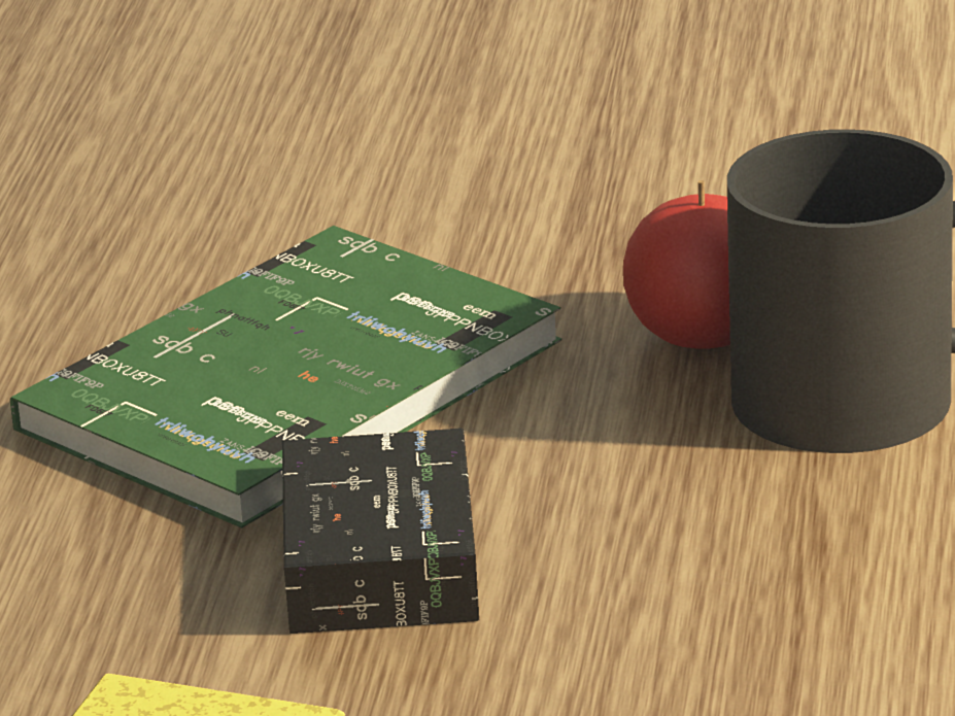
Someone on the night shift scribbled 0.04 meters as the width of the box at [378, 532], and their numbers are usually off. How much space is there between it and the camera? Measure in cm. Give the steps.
True size ≈ 6.8 cm
Opposite edges: (284, 537), (472, 524)
Apparent size = √((472 − 284)² + (537 − 524)²) = 188 px
Focal length ≈ 4080 px
Distance = focal length × true size ÷ apparent size = 4080 × 6.8 ÷ 188 = 147.6 cm
